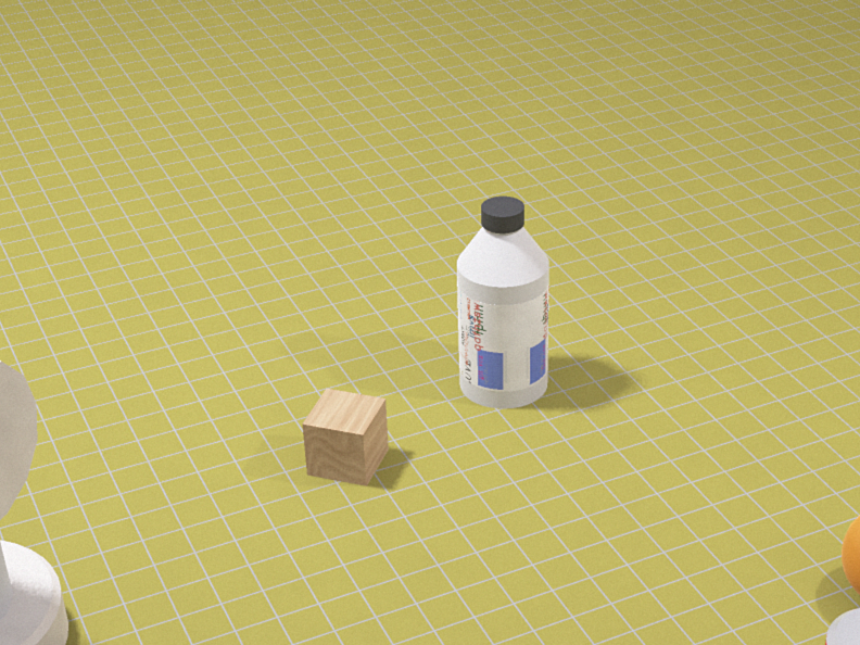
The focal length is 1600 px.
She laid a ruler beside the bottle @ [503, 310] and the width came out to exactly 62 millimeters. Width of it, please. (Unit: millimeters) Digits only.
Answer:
62
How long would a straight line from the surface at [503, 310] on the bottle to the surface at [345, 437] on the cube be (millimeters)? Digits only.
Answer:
142
